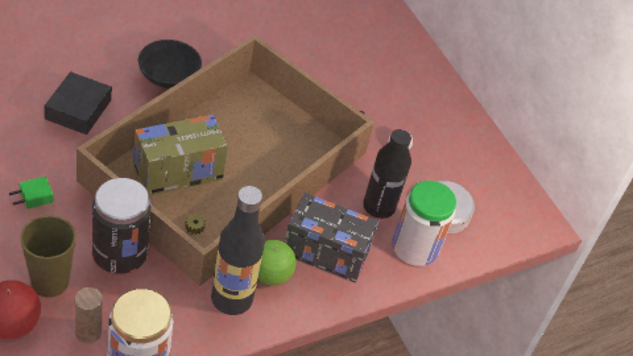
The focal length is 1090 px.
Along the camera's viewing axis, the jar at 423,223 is 1.57 m out.
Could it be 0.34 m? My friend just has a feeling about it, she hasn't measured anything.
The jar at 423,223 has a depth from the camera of 1.57 m.
